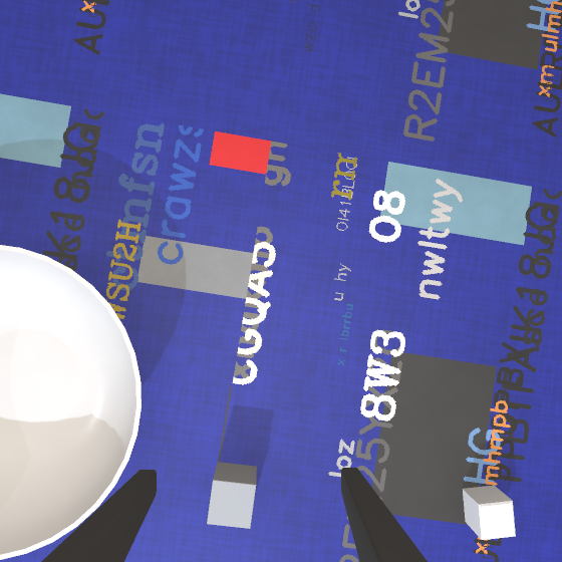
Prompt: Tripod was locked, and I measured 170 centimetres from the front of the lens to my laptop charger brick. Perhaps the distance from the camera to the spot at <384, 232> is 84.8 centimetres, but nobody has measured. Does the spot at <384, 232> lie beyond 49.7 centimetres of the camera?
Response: No.

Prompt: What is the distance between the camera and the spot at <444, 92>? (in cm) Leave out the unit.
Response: 31.3

